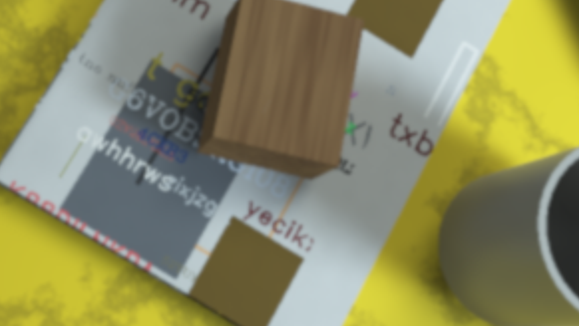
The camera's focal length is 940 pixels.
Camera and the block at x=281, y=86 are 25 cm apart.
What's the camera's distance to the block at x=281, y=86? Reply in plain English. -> It's 25 cm, as stated.
